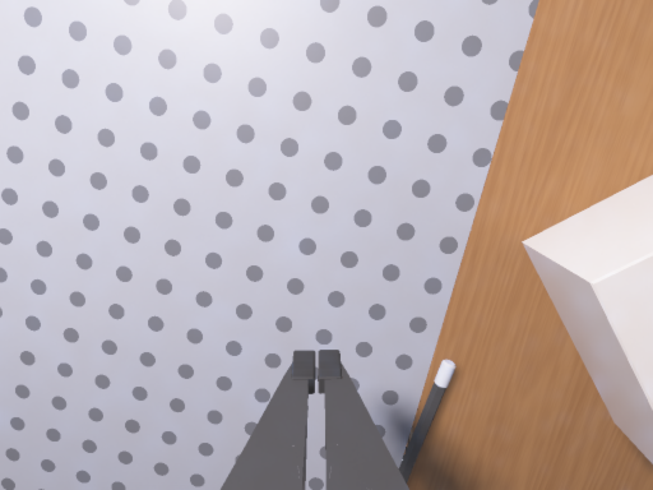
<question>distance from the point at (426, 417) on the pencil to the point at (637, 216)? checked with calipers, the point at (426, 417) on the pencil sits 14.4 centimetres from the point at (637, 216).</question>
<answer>It comes to 14.4 centimetres.</answer>
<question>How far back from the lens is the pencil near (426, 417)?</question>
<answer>24.4 centimetres.</answer>
